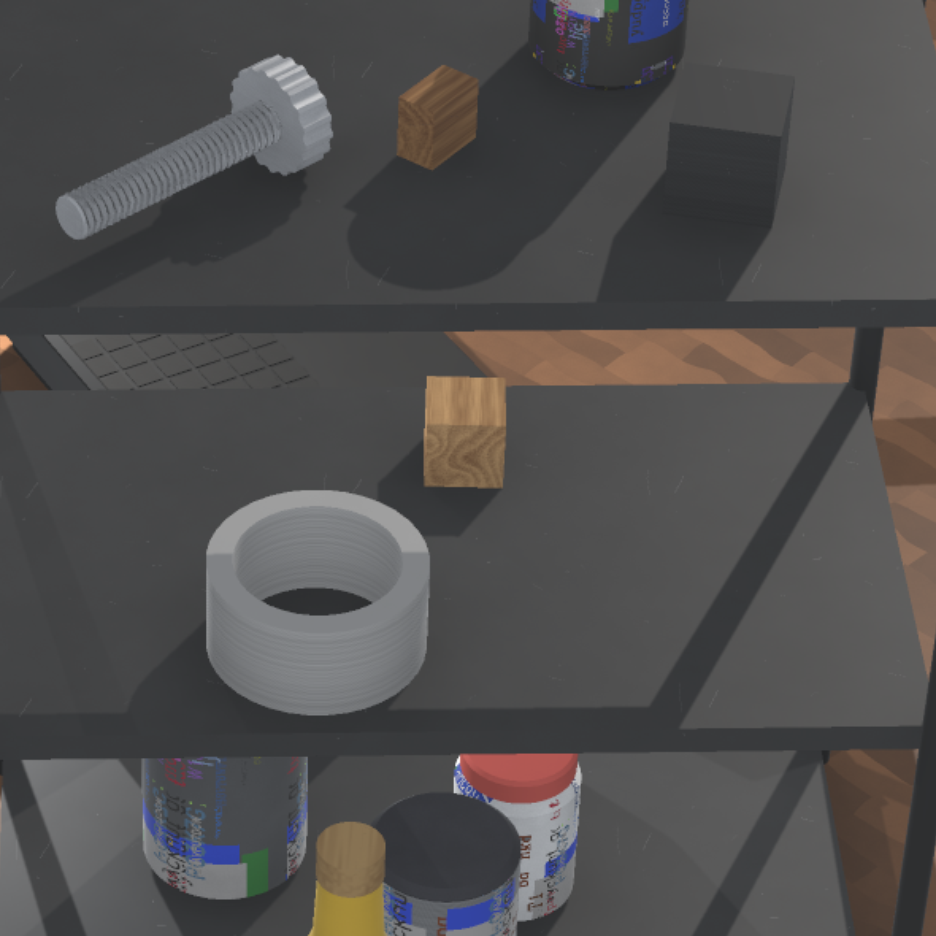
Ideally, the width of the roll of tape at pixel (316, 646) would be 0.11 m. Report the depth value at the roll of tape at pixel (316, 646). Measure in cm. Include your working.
Real size: about 9.7 cm
Opposite edges: (207, 602), (427, 602)
Apparent size = 427 - 207 = 220 px
Focal length: about 4190 px
Depth = focal length * real size / apparent size = 4190 * 9.7 / 220 = 184.7 cm
